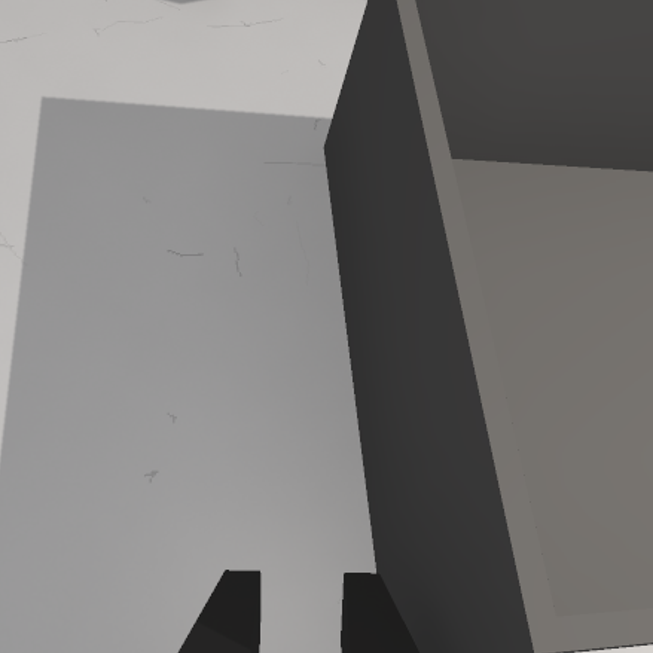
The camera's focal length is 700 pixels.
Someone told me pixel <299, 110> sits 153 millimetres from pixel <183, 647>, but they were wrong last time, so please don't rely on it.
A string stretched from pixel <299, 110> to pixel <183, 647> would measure 148 millimetres.
